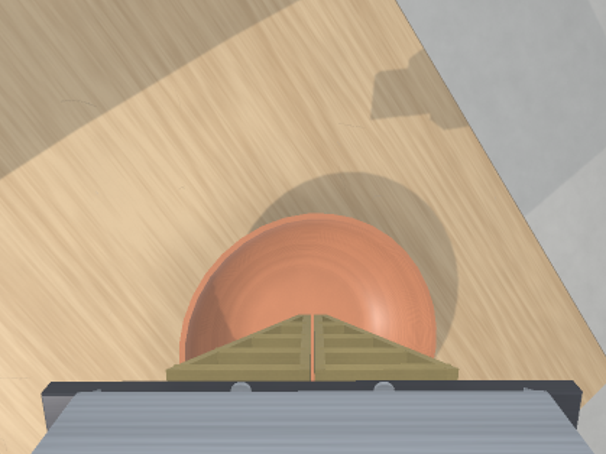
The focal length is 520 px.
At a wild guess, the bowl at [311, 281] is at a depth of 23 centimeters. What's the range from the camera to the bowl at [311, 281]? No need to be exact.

32 centimeters

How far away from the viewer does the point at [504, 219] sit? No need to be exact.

36 centimeters

